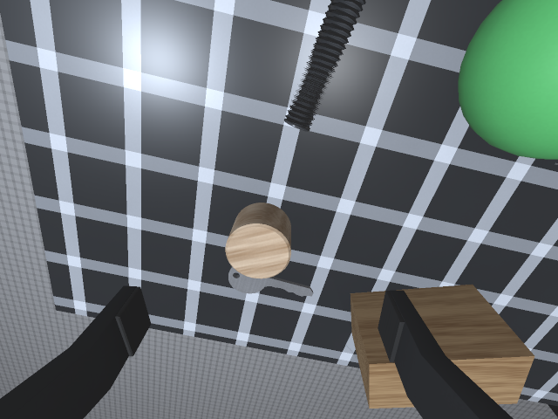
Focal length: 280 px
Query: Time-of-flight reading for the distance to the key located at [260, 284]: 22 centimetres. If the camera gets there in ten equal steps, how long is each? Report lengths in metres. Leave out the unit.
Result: 0.022
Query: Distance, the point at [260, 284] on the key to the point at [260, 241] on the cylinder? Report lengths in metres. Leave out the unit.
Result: 0.066
